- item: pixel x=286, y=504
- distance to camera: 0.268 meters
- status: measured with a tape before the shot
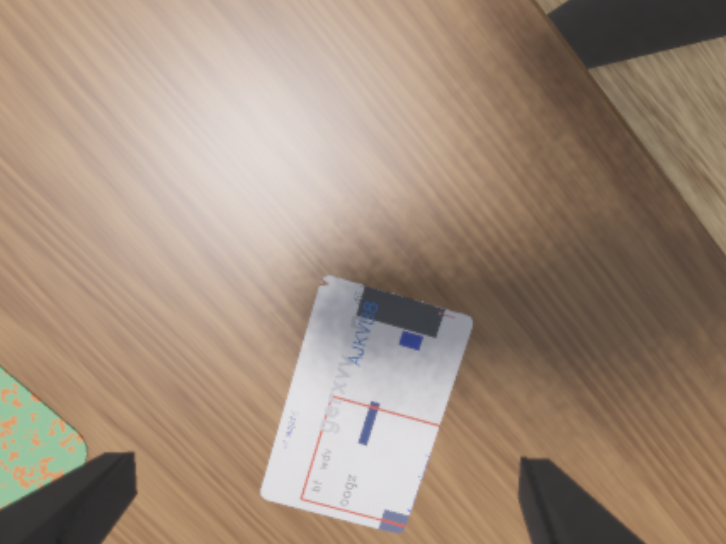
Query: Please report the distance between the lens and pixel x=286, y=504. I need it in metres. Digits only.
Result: 0.268
